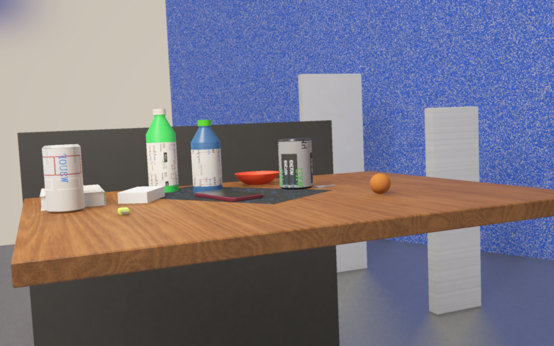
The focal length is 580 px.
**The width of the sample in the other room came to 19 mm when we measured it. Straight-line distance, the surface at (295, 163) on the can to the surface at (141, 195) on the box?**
It's about 335 mm.

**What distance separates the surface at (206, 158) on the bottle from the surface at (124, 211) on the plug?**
That's roughly 314 mm.

